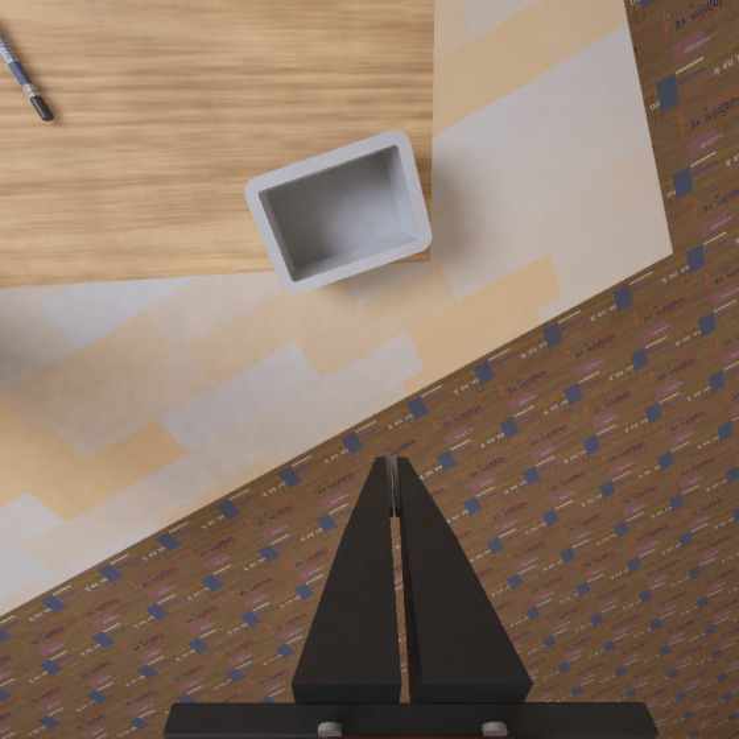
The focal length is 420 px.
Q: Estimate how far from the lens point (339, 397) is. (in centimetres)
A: 37 cm
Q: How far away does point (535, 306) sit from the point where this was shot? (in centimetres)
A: 36.1 cm
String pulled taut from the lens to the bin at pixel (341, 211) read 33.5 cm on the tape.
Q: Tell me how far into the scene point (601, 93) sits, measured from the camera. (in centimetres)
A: 33 cm
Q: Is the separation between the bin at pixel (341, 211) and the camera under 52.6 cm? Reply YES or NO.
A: YES
